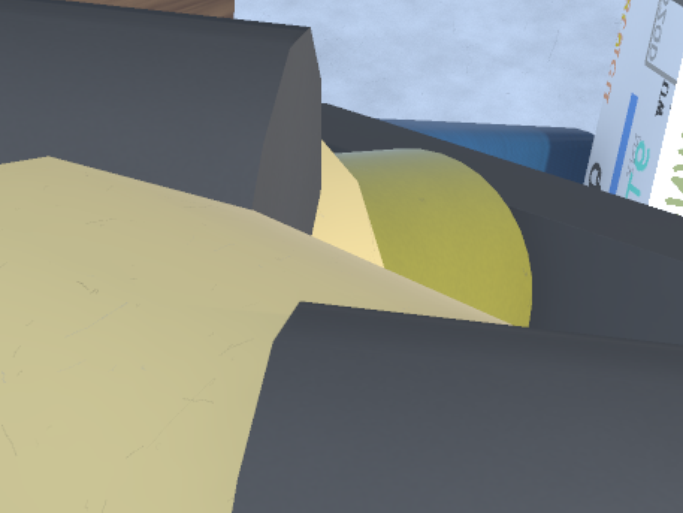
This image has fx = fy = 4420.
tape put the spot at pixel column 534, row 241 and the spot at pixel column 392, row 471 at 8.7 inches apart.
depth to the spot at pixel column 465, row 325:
14.3 inches.
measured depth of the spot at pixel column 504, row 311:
21.6 inches.
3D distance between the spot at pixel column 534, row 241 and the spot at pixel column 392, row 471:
8.7 inches.
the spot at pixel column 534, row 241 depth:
21.9 inches.
